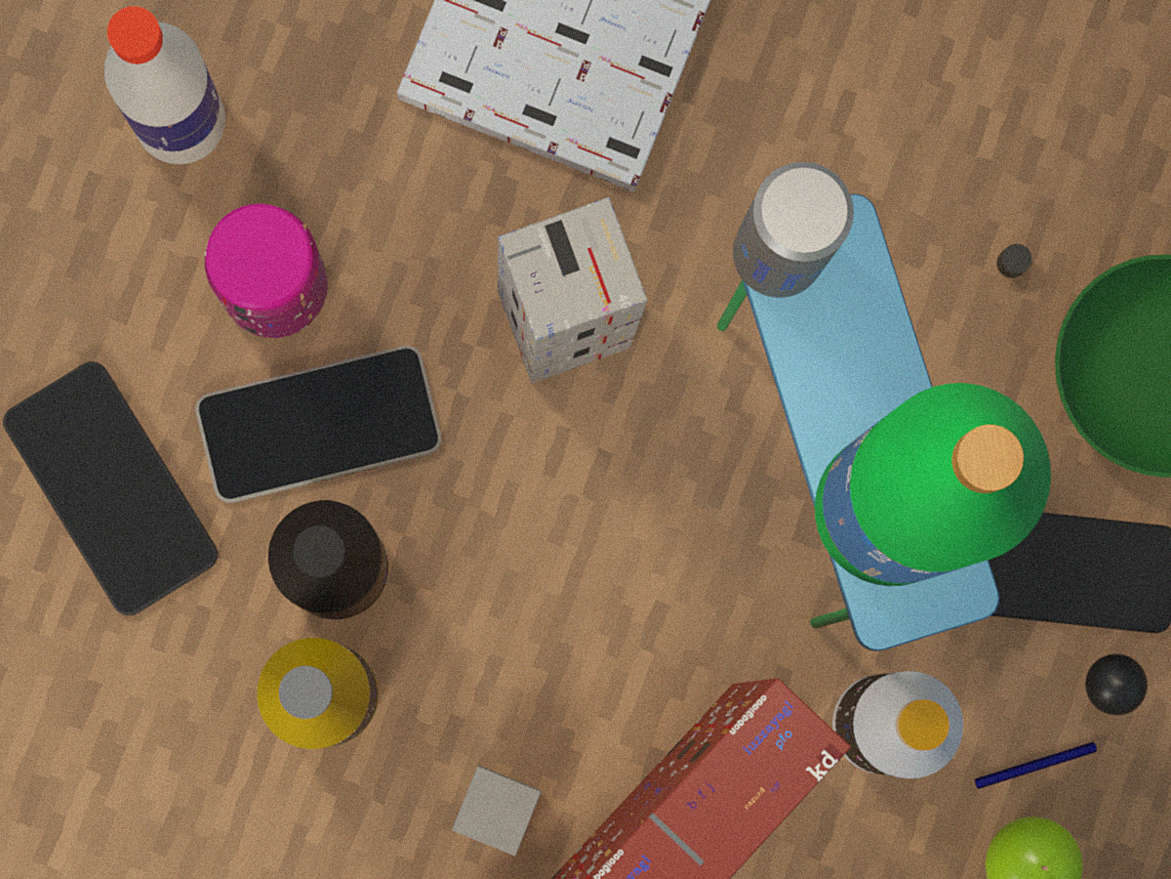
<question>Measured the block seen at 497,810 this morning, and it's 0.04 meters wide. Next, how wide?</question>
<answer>0.04 meters</answer>
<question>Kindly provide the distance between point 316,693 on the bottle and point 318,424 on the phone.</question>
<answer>approximately 0.25 meters</answer>
